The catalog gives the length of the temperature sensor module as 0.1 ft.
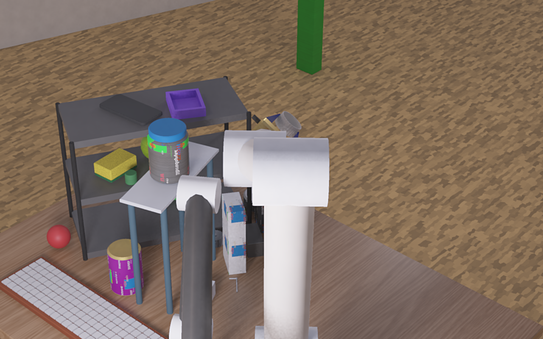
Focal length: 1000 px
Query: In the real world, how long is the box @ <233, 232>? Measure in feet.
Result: 0.6
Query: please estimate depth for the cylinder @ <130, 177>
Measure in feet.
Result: 7.5
